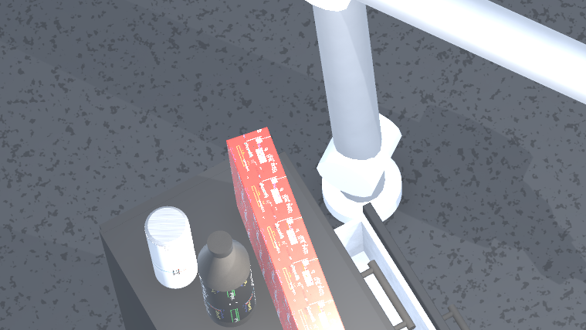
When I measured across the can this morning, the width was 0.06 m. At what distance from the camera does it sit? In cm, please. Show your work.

Physical size = 6.0 cm (as stated)
Edges: (150, 252), (192, 242)
Apparent size = √((192 − 150)² + (252 − 242)²) = 43 px
Focal length ≈ 3010 px
Distance = focal length × physical size ÷ apparent size = 3010 × 6.0 ÷ 43 = 420.0 cm
